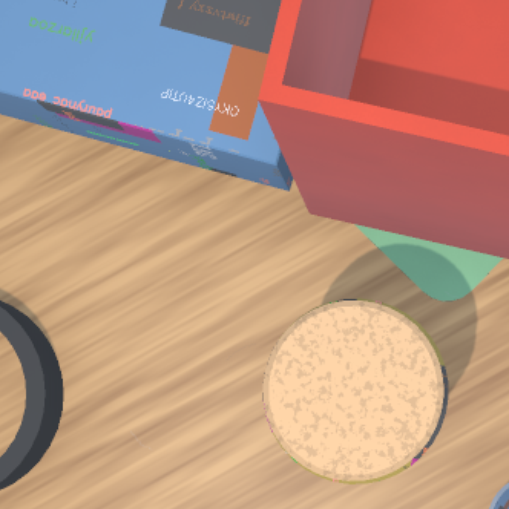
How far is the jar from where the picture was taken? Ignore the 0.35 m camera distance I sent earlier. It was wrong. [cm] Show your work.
Real size ≈ 5.6 cm
Edges: (264, 391), (446, 391)
Size in pixels = 446 - 264 = 182 px
Focal length ≈ 1000 px
Distance = focal length * real size / size in pixels = 1000 * 5.6 / 182 = 30.8 cm
